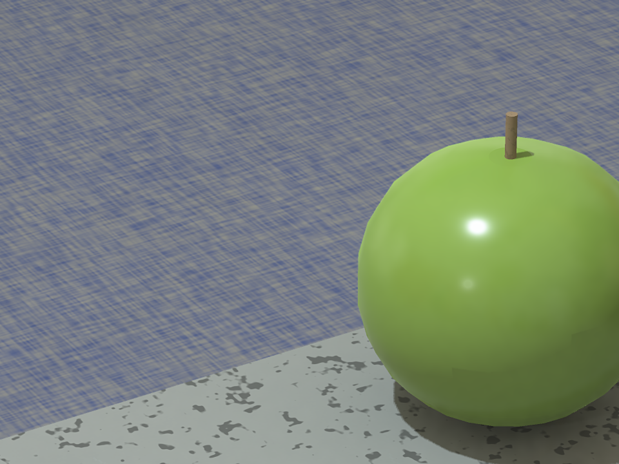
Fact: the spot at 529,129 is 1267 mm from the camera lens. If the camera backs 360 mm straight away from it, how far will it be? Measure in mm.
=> 1627 mm.
